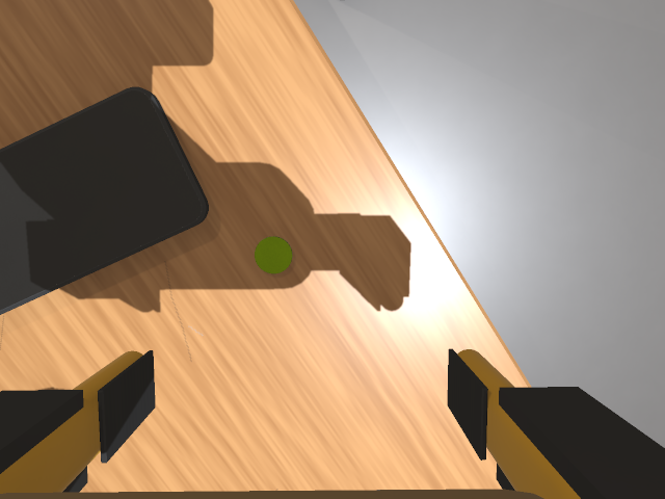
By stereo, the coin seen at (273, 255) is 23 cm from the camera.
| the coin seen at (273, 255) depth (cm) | 23 |
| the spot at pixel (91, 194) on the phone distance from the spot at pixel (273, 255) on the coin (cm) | 9 |
